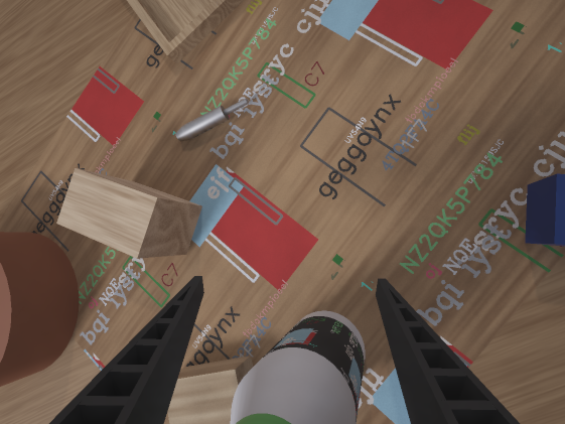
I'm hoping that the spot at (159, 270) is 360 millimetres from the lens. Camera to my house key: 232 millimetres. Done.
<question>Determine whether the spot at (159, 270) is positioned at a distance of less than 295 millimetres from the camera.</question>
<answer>yes</answer>
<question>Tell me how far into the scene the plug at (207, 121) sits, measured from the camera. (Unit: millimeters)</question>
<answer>228 millimetres</answer>
